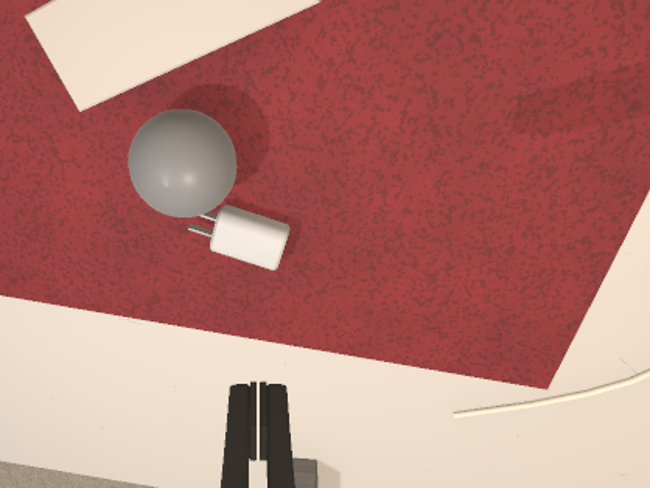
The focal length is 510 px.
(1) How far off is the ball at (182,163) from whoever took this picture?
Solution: 10.5 in.
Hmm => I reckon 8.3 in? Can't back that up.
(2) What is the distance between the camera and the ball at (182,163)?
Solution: 10.5 in.
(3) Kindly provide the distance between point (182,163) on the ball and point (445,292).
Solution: 7.9 in.
